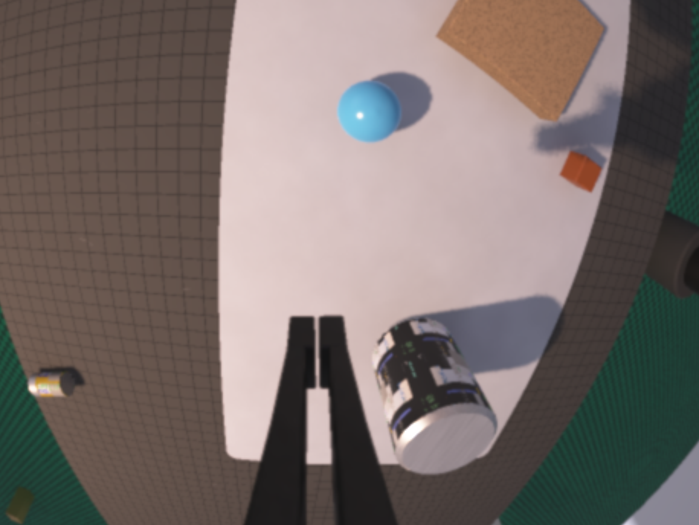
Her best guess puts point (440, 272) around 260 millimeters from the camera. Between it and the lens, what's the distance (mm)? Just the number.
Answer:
296
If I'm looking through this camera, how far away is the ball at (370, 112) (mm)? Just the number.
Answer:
203
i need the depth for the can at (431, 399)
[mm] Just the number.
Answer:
224
